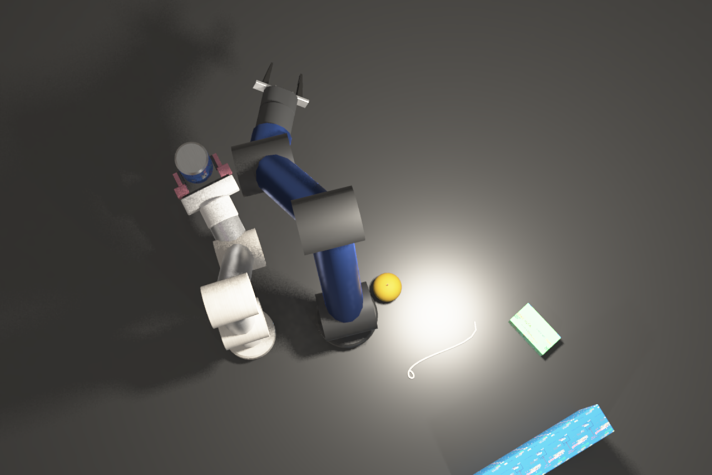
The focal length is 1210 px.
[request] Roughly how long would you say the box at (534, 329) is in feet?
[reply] The true length of the box at (534, 329), not its pixel size, is 0.3 ft.
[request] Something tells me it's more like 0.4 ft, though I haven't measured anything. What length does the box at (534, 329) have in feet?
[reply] The span of the box at (534, 329) along its longest direction is 0.3 ft.
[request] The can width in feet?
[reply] Edge to edge, the can spans 0.2 ft.
